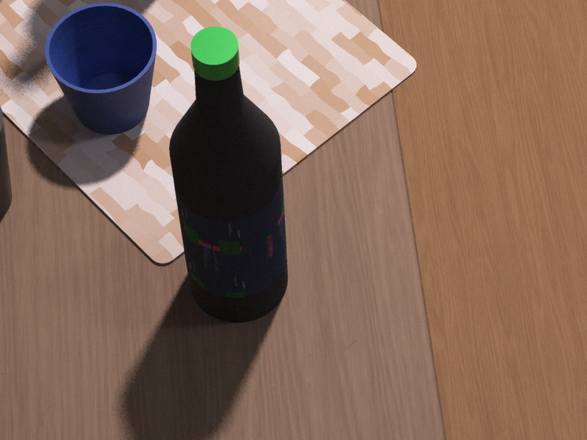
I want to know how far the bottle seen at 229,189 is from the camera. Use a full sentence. The distance between the lens and the bottle seen at 229,189 is 119.7 centimeters.
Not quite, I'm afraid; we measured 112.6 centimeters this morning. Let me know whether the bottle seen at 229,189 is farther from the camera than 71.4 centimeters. Yes.
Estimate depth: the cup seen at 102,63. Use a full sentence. The camera sees the cup seen at 102,63 at a depth of 137.6 centimeters.
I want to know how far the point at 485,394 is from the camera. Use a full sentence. In camera coordinates, the point at 485,394 has a depth of 200.3 centimeters.
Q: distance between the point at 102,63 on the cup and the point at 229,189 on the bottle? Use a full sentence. Measured point to point, the point at 102,63 on the cup and the point at 229,189 on the bottle are 29 centimeters apart.
